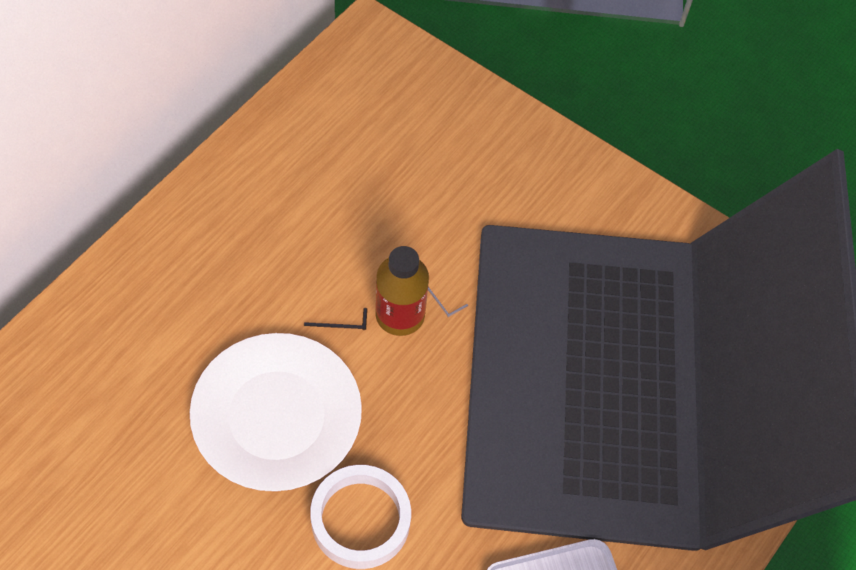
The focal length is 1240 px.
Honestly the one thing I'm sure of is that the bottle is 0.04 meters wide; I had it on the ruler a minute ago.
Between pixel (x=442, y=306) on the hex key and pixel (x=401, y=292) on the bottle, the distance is 0.08 meters.
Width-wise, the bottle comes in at 0.04 meters.
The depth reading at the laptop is 0.98 meters.
